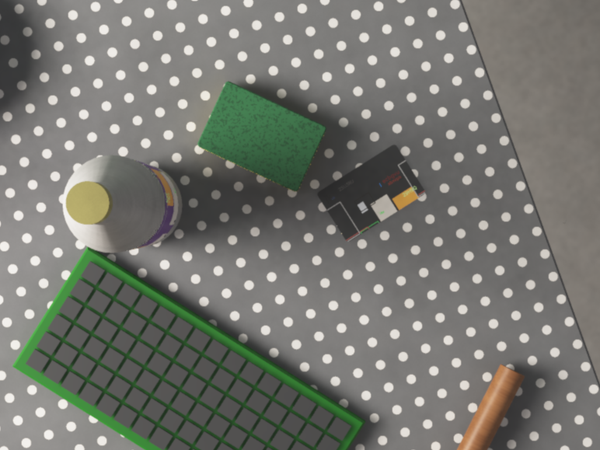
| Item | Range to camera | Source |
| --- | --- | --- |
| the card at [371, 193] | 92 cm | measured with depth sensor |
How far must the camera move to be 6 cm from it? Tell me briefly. Going by the figure you gave, it's 86 cm.
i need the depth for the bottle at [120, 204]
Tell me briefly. 73 cm from the camera.
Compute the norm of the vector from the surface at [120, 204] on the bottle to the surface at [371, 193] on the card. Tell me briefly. 25 cm
